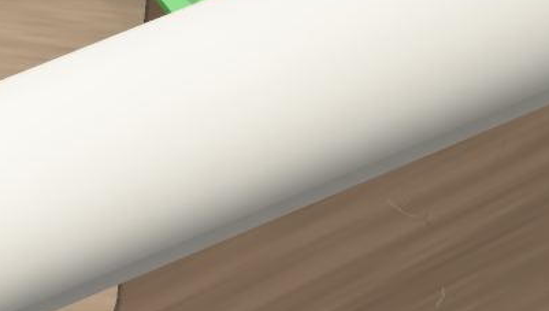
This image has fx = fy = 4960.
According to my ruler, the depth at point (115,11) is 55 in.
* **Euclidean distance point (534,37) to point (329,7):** 1.8 in
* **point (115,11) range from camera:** 55 in
